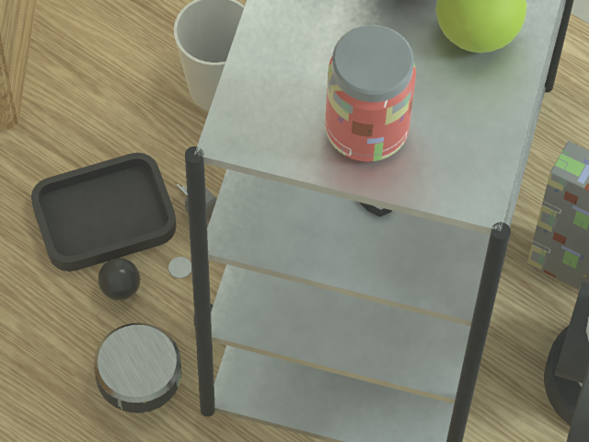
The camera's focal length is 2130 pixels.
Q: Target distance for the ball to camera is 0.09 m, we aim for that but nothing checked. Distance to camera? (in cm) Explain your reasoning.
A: Real span ≈ 4.1 cm
Edge pixels: (104, 294), (133, 264)
Span in the image = √((133 - 104)² + (294 - 264)²) = 42 px
Depth = focal length · real span / span in the image = 2130 · 4.1 / 42 = 207.9 cm
